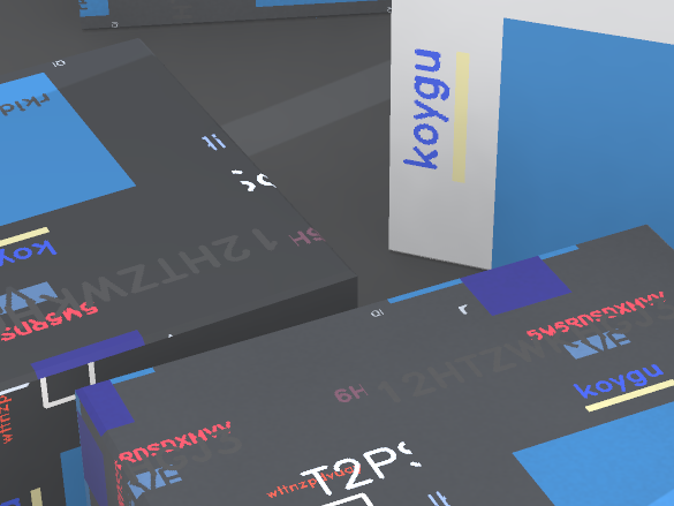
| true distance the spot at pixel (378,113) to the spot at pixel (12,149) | 8 centimetres |
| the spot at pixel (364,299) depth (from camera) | 31.7 centimetres |
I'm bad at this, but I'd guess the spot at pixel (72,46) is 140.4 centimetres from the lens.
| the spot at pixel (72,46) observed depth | 38 centimetres |
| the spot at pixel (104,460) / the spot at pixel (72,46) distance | 14.5 centimetres |
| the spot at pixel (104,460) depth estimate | 25.2 centimetres |
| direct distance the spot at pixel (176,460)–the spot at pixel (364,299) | 7.8 centimetres |
